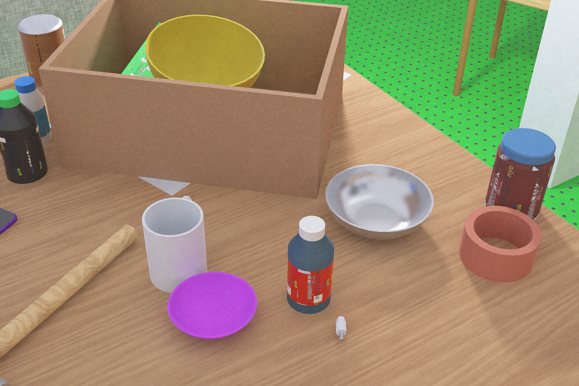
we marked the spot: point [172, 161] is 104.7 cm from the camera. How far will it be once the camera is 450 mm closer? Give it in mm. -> 597 mm
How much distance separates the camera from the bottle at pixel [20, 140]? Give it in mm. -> around 1015 mm
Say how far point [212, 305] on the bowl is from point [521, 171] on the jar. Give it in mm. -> around 427 mm
